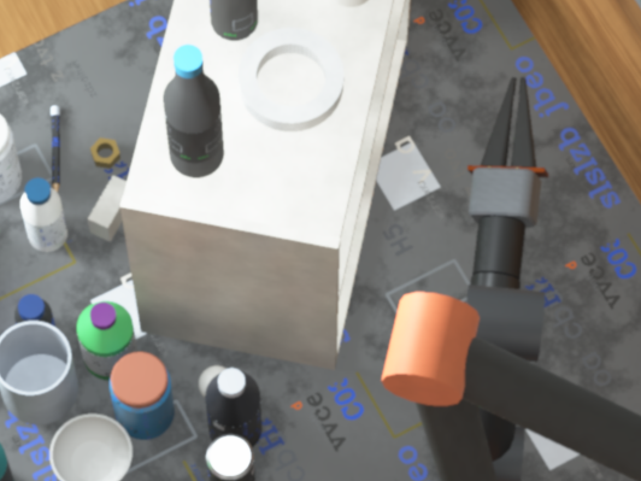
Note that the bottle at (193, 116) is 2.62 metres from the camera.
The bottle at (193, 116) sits 2.62 metres from the camera.
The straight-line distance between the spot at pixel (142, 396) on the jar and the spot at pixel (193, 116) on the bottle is 0.41 metres.
